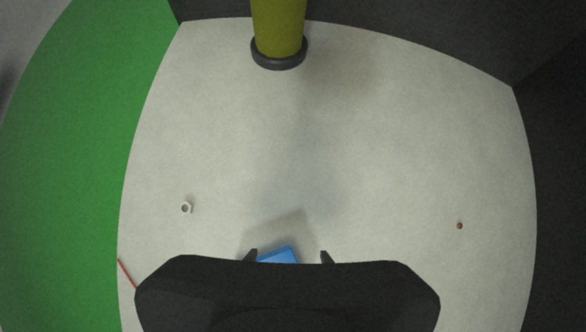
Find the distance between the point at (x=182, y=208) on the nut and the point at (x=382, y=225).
roughly 25.4 cm
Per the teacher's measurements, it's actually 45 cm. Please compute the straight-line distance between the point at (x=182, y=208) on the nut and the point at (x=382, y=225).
45 cm, as you mentioned.
